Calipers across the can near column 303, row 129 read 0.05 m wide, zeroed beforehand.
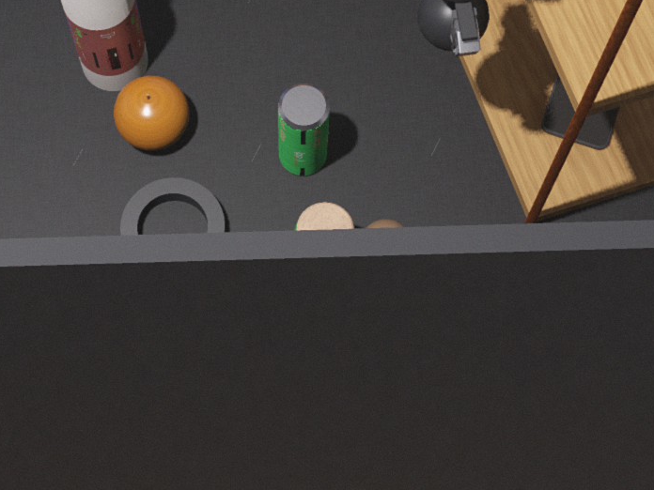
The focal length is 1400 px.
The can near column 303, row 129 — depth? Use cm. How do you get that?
True span = 5.0 cm, as given
Edges: (278, 129), (328, 129)
Span in pixels = 328 - 278 = 50 px
Depth = focal length × true span / span in pixels = 1400 × 5.0 / 50 = 140.0 cm
